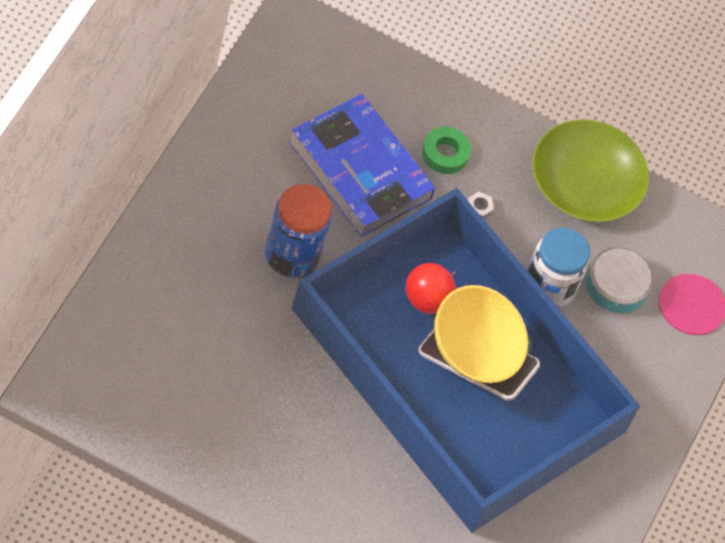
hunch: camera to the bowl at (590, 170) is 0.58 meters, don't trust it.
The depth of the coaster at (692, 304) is 4.02 meters.
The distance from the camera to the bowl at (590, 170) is 4.1 meters.
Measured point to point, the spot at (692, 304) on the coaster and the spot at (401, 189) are 0.42 meters apart.
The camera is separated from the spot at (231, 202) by 3.99 meters.
